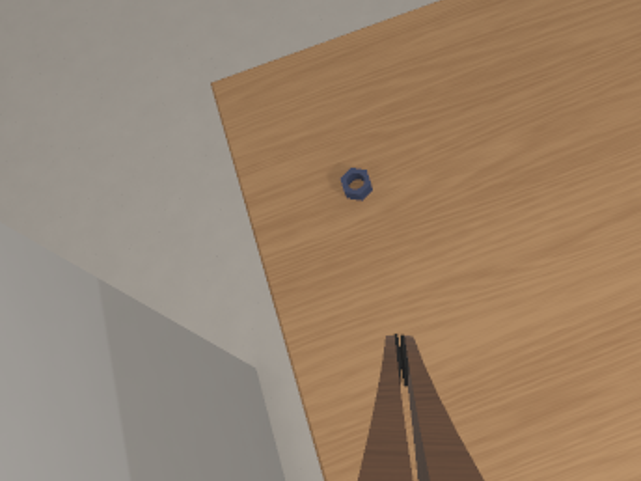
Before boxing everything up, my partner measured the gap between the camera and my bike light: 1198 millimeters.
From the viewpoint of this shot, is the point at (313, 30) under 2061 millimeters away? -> Yes
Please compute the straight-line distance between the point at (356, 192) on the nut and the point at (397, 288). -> 71 millimeters
